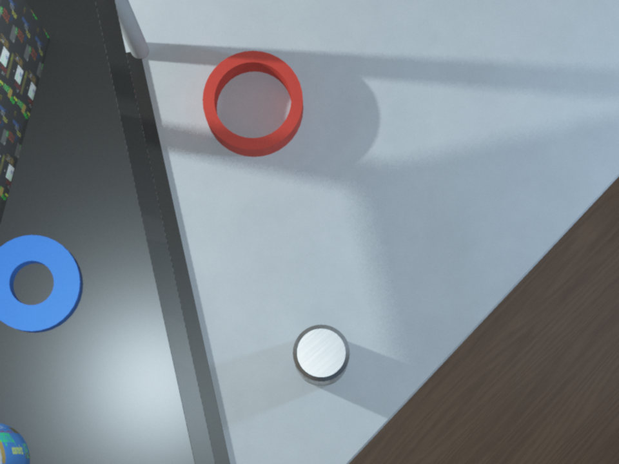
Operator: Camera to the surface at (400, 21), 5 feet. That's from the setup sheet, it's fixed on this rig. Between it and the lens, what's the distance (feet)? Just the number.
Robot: 5
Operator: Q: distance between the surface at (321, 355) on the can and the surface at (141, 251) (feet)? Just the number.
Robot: 1
